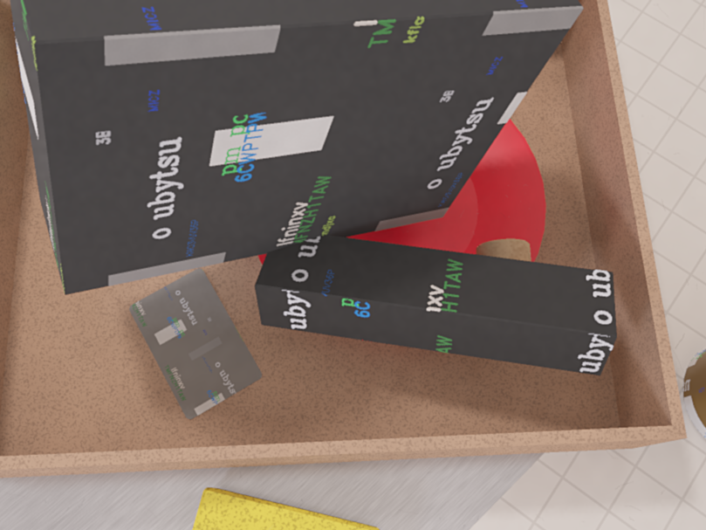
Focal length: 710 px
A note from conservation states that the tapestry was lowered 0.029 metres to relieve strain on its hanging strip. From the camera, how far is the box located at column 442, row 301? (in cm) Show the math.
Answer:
True size ≈ 18.8 cm
Edges: (258, 277), (615, 325)
Apparent size = √((615 - 258)² + (325 - 277)²) = 360 px
Distance = focal length · true size / apparent size = 710 · 18.8 / 360 = 37.1 cm
